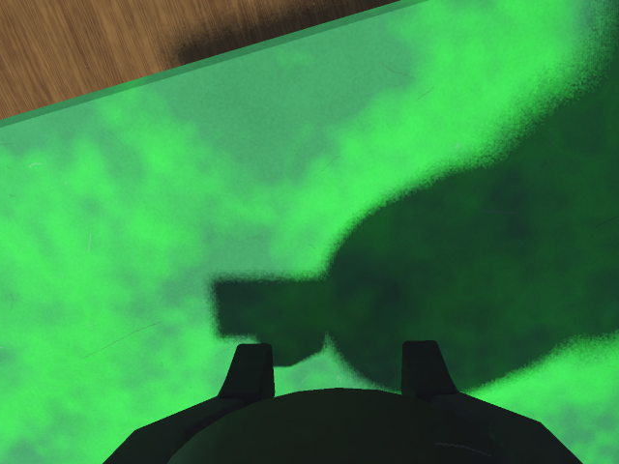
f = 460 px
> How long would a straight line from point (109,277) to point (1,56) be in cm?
107.7 cm
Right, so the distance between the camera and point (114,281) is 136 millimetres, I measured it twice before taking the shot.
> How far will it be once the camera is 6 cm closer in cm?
7.6 cm
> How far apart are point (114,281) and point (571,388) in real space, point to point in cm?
14.3 cm
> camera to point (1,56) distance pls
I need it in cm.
97.9 cm
